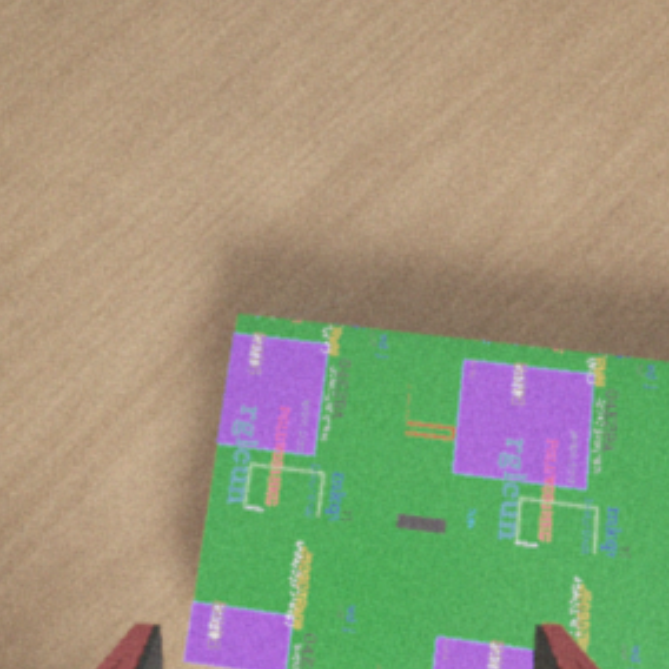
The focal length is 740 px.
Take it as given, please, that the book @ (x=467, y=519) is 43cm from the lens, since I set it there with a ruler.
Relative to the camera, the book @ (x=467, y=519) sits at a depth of 43cm.
